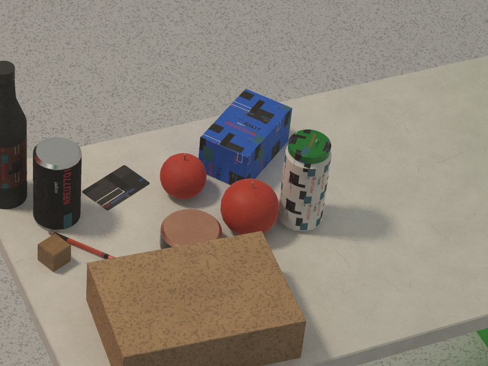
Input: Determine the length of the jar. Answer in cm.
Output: 15 cm.
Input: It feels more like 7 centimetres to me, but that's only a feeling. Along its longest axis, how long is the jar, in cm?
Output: 15 cm.
